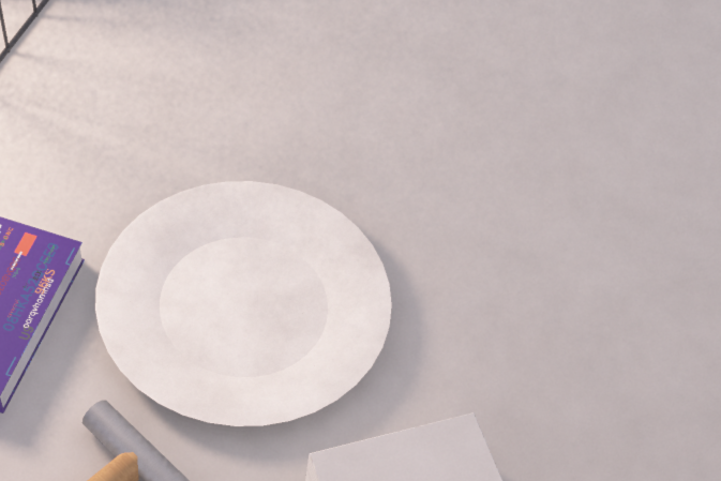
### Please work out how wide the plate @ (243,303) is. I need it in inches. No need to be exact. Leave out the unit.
10

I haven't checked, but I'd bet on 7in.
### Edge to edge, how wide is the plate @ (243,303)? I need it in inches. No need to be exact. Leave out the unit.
10

